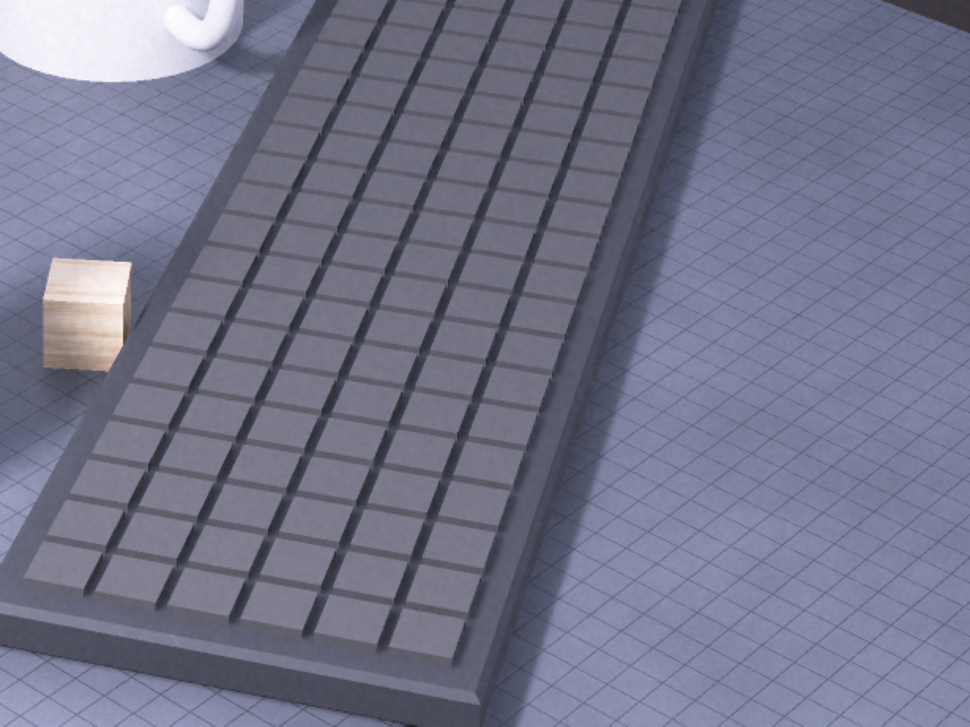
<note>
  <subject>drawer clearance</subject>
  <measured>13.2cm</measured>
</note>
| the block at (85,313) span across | 2.5cm |
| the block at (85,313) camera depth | 94.8cm |
